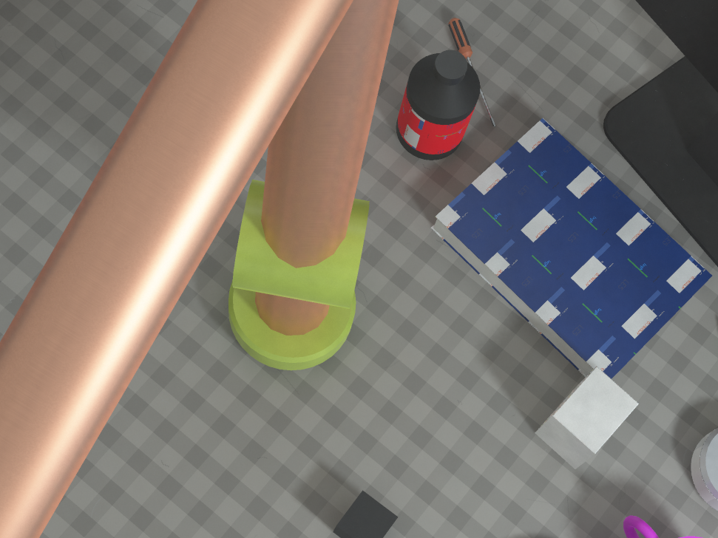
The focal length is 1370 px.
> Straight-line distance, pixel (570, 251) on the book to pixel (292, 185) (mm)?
429
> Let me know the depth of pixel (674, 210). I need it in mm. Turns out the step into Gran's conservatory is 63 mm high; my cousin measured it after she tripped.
1374
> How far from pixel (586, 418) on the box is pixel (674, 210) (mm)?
268
